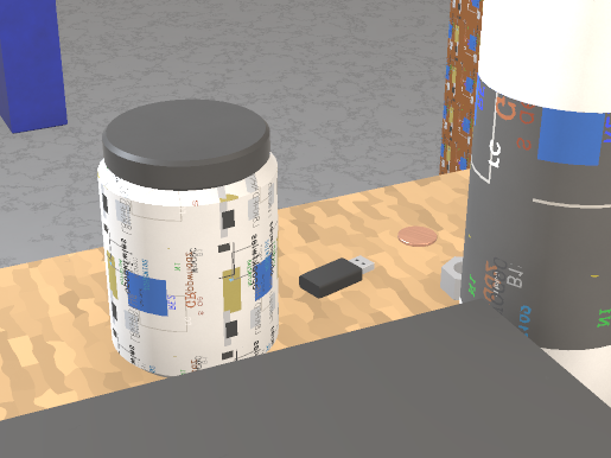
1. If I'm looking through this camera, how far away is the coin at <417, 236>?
~69.5 cm
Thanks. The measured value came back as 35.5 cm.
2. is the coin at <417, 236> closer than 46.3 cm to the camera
yes
